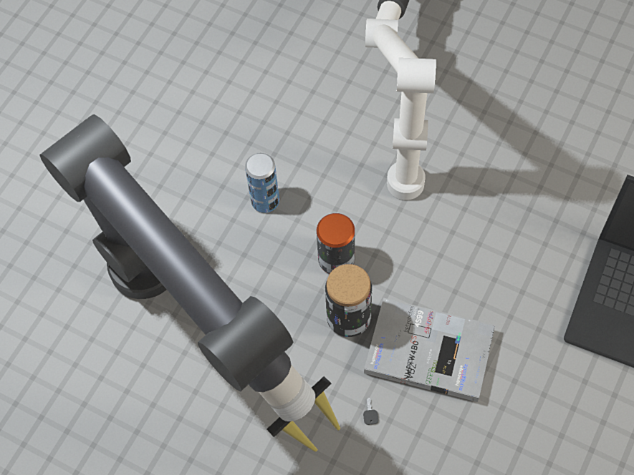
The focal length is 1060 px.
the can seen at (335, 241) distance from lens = 6 ft
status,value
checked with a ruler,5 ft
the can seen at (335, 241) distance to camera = 5 ft
